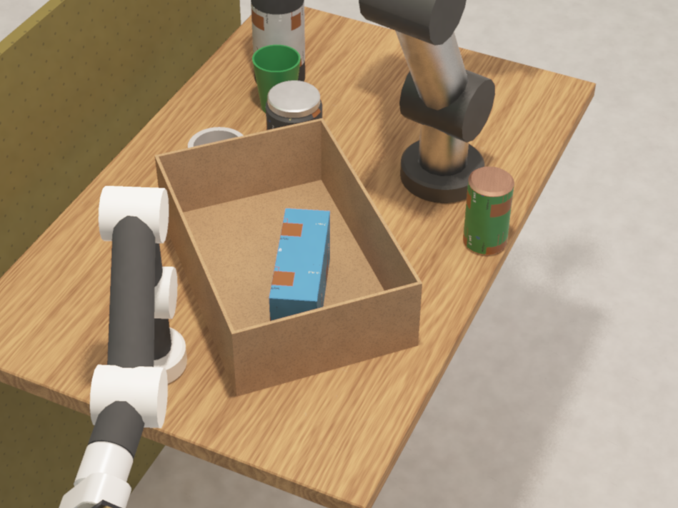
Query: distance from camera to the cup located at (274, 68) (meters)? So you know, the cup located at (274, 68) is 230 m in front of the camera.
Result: 230 m can't be right. It looks like about 2.16 m.
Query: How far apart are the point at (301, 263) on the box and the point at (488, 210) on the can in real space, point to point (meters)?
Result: 0.29 m
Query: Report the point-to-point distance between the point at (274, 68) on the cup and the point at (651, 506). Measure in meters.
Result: 1.24 m
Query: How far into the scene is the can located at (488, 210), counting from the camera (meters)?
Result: 1.85 m
